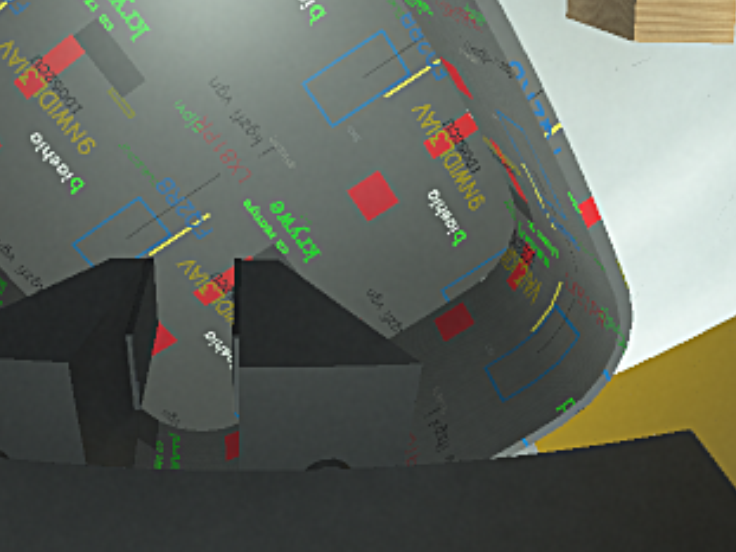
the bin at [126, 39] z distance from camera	8 in
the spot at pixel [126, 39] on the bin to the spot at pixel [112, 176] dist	2.1 in
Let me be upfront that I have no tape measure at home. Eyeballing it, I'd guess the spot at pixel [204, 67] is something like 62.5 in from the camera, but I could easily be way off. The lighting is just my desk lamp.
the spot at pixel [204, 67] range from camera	8.5 in
